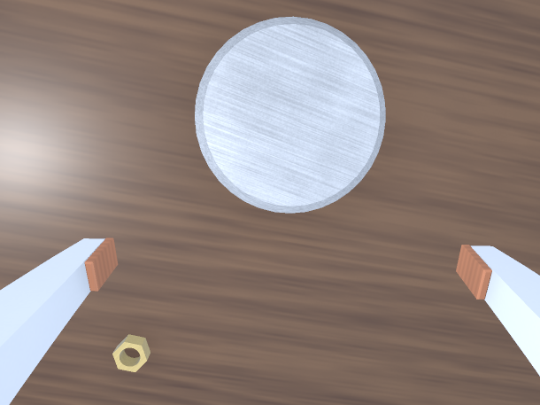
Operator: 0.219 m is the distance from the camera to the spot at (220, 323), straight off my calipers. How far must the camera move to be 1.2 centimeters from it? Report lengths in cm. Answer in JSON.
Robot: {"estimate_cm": 20.7}
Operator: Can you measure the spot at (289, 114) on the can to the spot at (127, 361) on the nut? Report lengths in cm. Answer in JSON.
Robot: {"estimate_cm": 15.9}
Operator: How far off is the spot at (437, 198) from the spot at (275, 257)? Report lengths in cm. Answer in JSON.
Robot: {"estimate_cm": 9.5}
